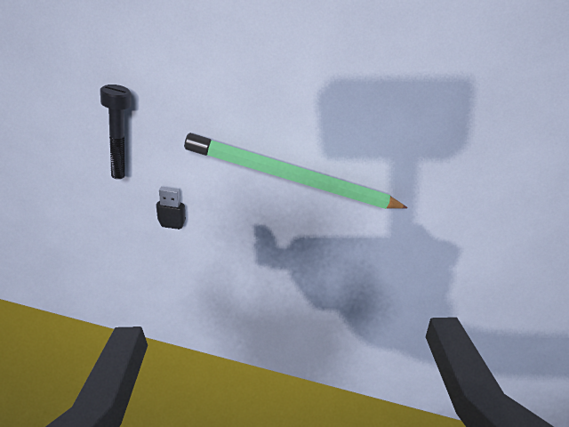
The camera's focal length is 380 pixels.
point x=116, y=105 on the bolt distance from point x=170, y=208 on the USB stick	73 mm
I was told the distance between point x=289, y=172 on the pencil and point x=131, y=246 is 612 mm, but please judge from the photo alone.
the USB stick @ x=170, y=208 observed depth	247 mm
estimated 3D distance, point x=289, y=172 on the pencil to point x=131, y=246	140 mm
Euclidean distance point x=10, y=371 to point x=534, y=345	2007 mm
